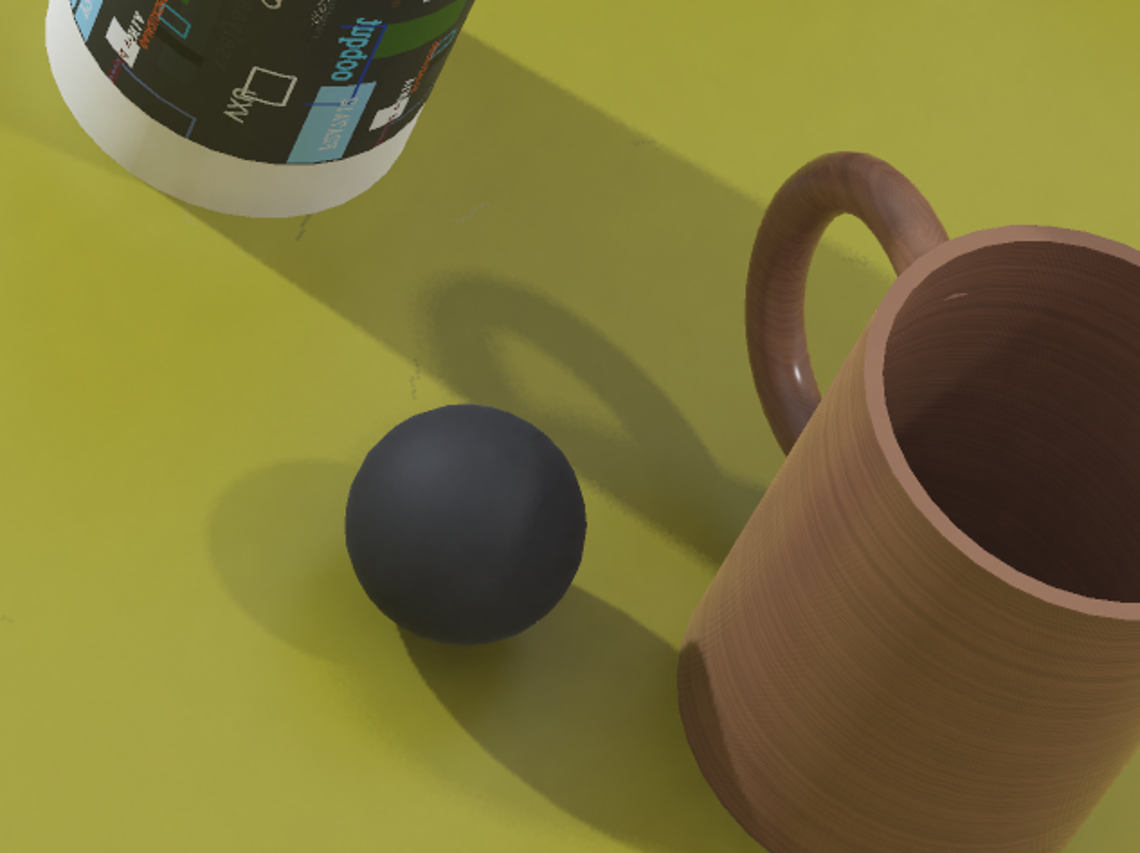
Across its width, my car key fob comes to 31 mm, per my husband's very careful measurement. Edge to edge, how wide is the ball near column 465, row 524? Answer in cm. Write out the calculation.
Distance from the camera ≈ 97.6 cm
Endpoints: (358, 471), (571, 577)
Apparent size = sqrt((571 - 358)^2 + (577 - 471)^2) = 238 px
Focal length ≈ 6220 px
Actual size = distance from the camera * apparent size / focal length = 97.6 * 238 / 6220 = 3.7 cm
